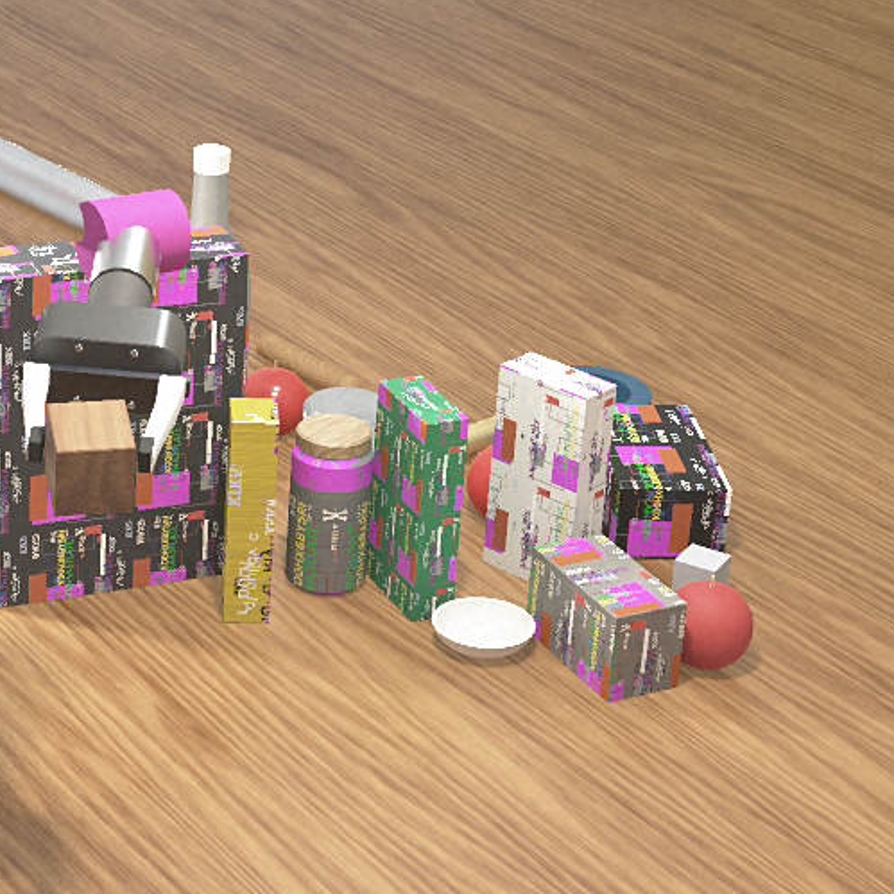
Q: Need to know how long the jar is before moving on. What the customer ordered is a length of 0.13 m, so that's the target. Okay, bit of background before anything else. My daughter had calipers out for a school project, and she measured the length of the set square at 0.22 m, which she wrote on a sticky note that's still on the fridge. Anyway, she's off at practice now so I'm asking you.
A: 0.15 m
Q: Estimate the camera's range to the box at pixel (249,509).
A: 2.1 m
